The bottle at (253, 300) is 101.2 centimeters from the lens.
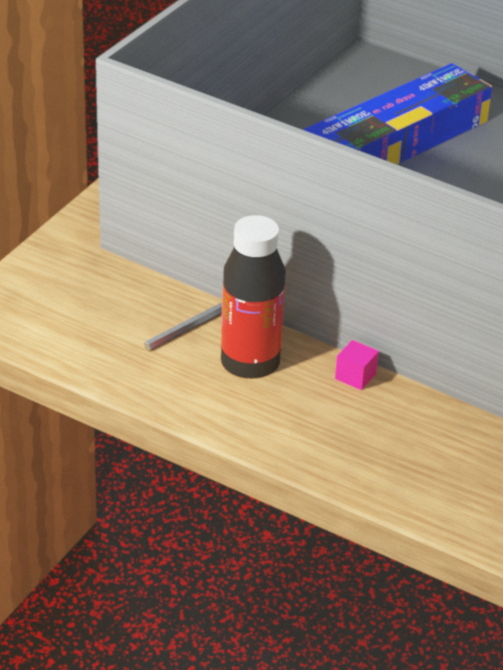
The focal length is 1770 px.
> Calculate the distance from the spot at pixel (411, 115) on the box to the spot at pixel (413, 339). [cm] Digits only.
23.9
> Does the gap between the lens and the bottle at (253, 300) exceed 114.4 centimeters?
Nope
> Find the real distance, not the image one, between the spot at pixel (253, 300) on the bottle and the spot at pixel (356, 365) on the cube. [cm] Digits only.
7.5
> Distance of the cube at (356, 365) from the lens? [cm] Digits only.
103.6
